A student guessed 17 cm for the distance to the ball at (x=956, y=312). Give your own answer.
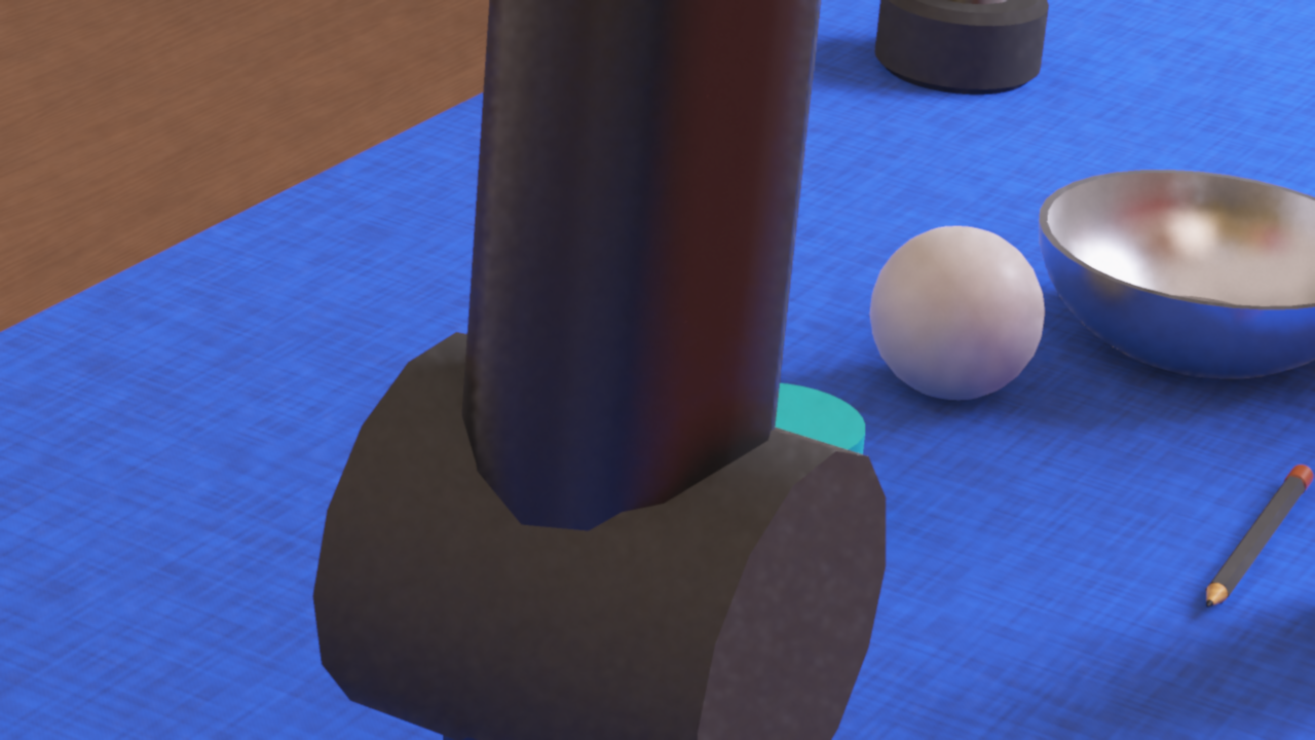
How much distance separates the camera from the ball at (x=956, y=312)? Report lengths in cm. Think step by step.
Actual size ≈ 5.6 cm
Opposite edges: (887, 261), (1025, 364)
Apparent size = √((1025 − 887)² + (364 − 261)²) = 172 px
Focal length ≈ 3470 px
Depth = focal length × actual size ÷ apparent size = 3470 × 5.6 ÷ 172 = 113.0 cm
